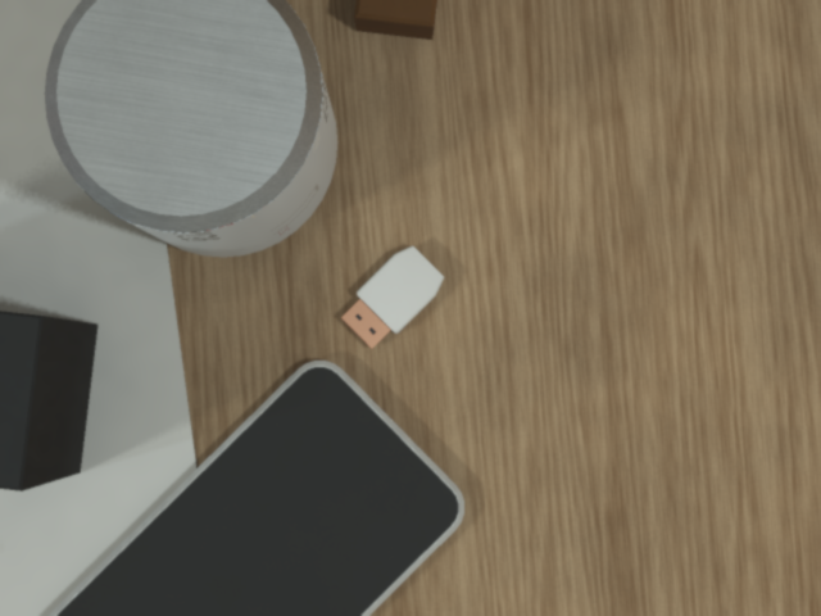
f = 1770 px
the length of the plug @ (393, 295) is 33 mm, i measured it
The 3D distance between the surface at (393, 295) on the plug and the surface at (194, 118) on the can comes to 123 mm.
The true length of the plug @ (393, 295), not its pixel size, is 33 mm.
